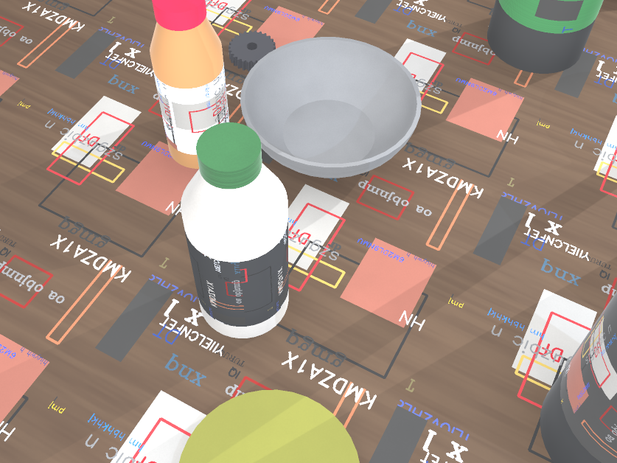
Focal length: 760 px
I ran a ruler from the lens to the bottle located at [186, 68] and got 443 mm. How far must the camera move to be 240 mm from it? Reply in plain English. It works out to 203 mm.
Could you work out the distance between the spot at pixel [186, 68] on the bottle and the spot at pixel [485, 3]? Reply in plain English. Straight line: 296 mm.
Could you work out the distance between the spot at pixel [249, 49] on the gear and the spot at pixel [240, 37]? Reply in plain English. It comes to 11 mm.
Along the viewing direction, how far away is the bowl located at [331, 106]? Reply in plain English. 547 mm.
